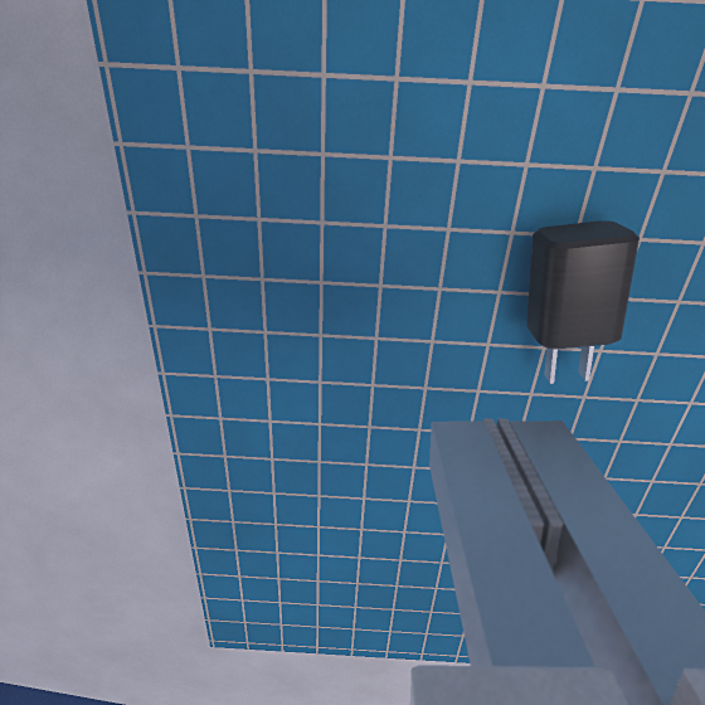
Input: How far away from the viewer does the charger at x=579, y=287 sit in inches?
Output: 5.7 inches
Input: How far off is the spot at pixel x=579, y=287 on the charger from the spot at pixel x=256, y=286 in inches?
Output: 4.4 inches
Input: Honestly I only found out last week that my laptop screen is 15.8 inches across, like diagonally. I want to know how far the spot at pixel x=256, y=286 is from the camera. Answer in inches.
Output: 6.8 inches
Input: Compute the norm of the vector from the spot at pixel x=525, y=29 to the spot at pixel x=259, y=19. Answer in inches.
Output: 3 inches
